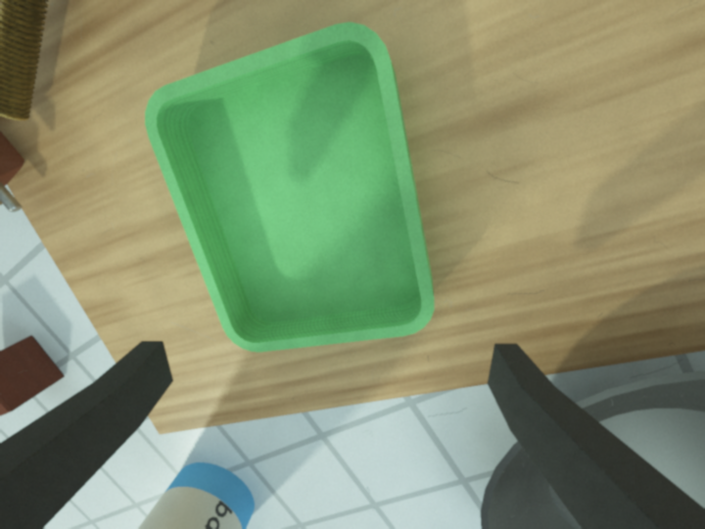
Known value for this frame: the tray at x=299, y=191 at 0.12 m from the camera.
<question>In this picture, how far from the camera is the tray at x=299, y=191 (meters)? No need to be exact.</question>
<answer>0.12</answer>
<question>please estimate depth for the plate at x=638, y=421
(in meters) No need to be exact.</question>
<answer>0.12</answer>
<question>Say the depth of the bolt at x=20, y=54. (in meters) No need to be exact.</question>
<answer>0.11</answer>
